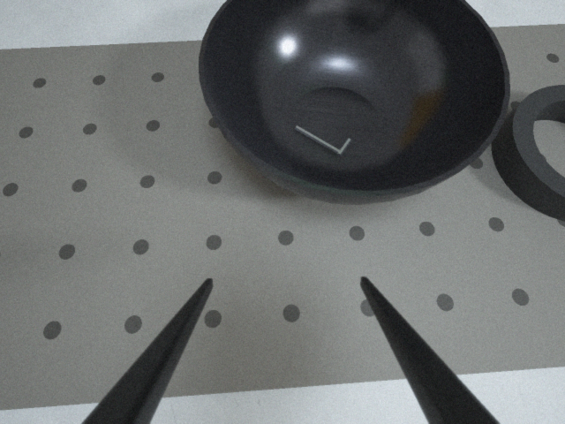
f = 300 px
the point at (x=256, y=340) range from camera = 19.1 centimetres
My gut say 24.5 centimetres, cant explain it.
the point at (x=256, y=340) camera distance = 19.1 centimetres
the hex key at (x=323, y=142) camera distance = 23.3 centimetres
